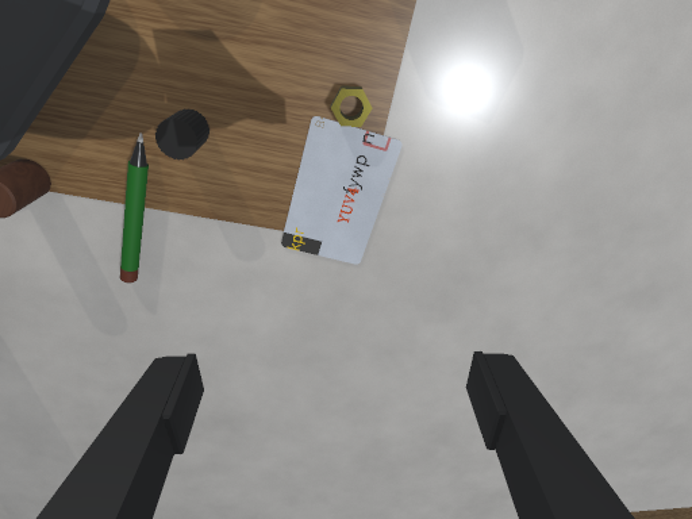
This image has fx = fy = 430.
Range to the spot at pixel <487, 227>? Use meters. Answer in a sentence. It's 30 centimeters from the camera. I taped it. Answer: The spot at pixel <487, 227> is at a depth of 0.3 m.
